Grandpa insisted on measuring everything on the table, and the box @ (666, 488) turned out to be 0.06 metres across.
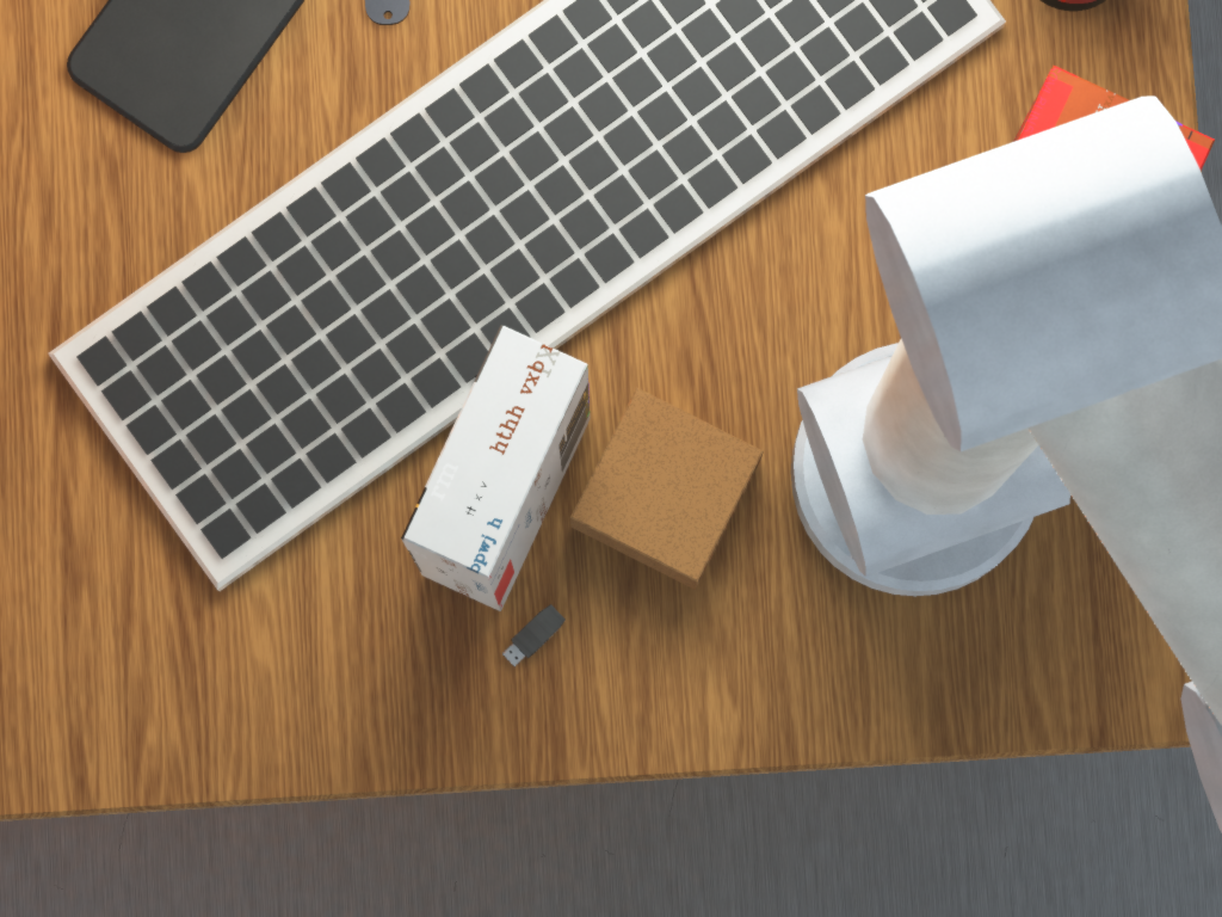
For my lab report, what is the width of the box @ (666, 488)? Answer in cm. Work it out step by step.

Physical size ≈ 6.0 cm, as given
So the width is 6.0 cm.
